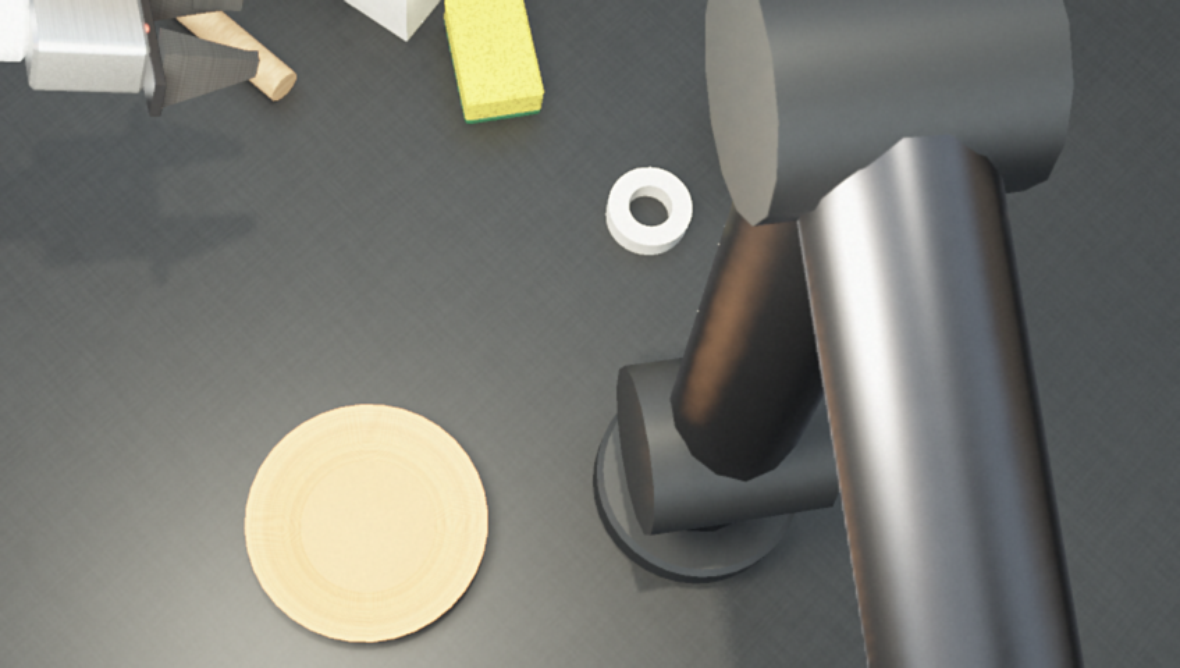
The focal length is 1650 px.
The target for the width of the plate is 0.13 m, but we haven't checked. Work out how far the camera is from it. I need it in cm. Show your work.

True size ≈ 15.5 cm
Endpoints: (245, 523), (486, 523)
Size in pixels = 486 - 245 = 241 px
Depth = focal length · true size / size in pixels = 1650 · 15.5 / 241 = 106.1 cm
